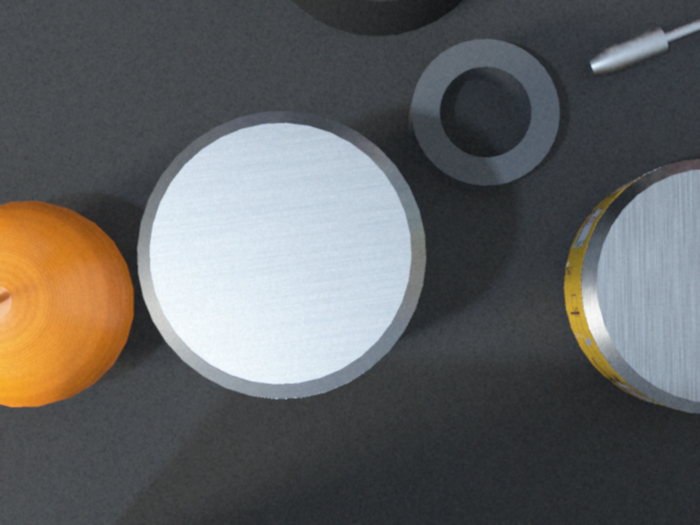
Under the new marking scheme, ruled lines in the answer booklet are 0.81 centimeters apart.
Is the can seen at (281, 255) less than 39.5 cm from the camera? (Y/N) Y.
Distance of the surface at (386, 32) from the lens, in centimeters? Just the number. 36
